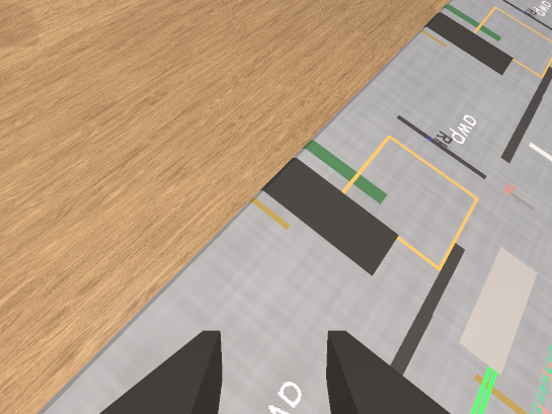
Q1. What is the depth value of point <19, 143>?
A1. Depth: 84.5 cm.

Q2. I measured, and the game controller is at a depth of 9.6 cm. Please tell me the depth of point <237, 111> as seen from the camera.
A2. The depth is 102.4 cm.

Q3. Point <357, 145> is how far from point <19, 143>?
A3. Approximately 87.1 cm.

